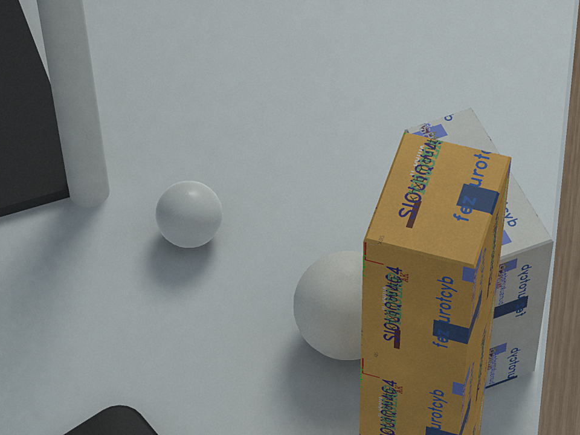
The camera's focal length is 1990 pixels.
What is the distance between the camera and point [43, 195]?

83.8 cm

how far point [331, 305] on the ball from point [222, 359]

5.8 cm

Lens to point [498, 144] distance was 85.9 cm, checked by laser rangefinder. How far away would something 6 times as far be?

515.4 cm

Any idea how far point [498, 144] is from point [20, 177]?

20.5 cm

